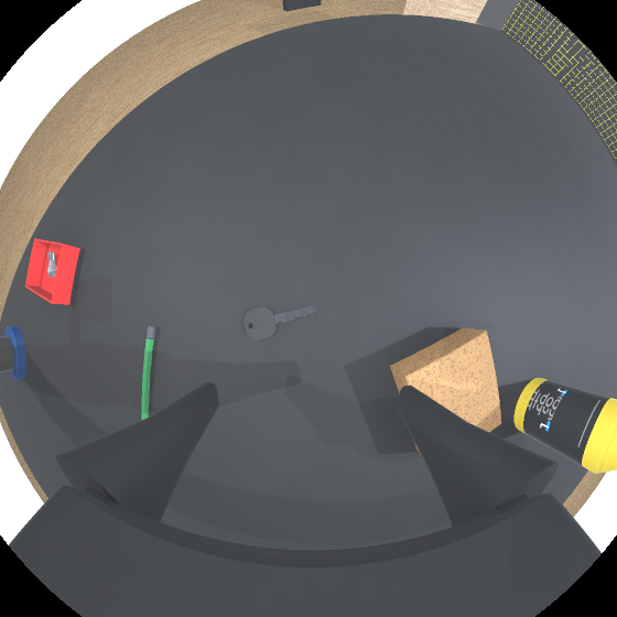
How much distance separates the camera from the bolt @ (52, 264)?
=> 159 mm
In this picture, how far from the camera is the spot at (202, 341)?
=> 167 mm
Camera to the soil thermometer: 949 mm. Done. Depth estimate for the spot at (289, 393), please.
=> 165 mm
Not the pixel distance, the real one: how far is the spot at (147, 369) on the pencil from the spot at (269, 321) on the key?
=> 114 mm
